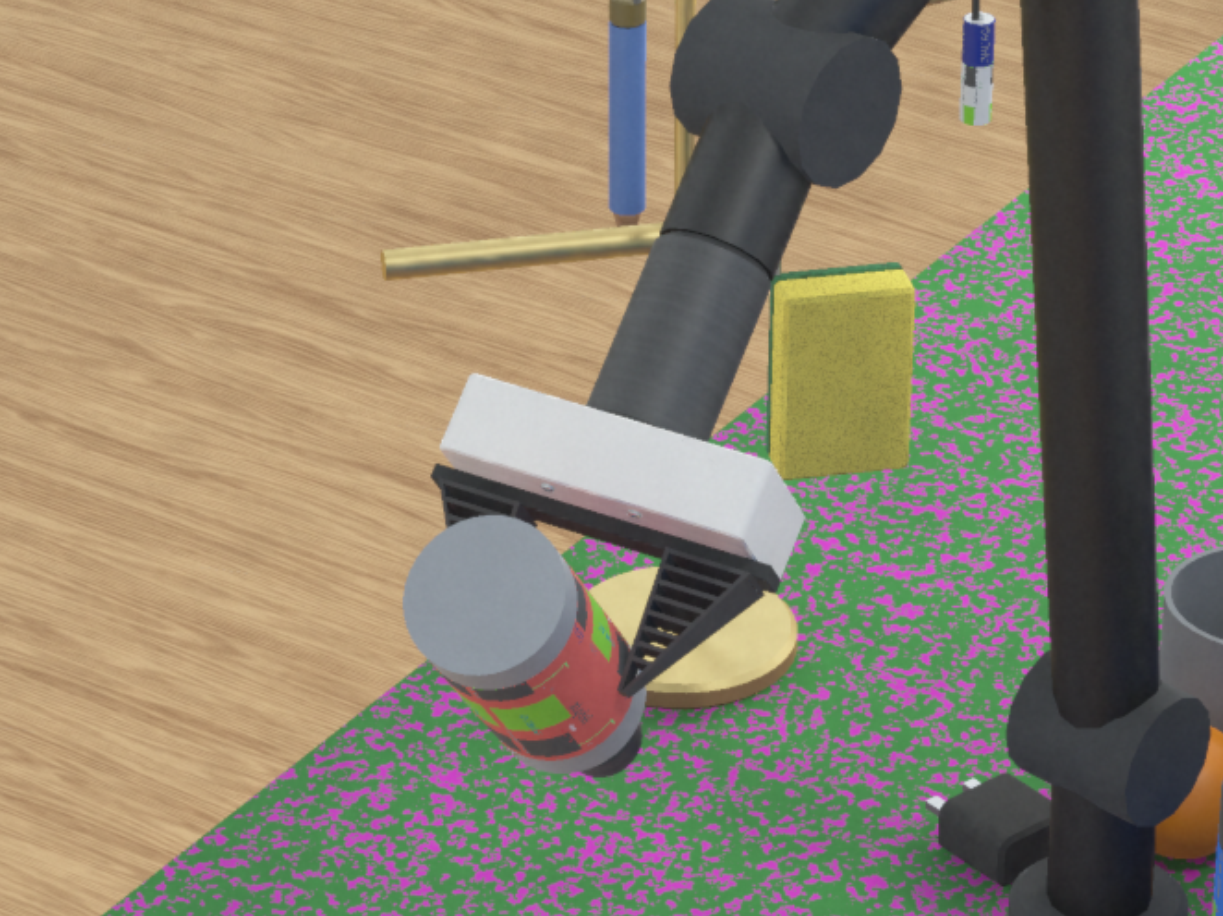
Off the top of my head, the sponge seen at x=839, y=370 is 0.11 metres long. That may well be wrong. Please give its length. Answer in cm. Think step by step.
Distance: about 204.9 cm
Edges: (837, 473), (843, 266)
Size in the image = sqrt((843 - 837)^2 + (473 - 266)^2) = 207 px
Focal length: about 4950 px
Real size = distance * size in the image / focal length = 204.9 * 207 / 4950 = 8.6 cm
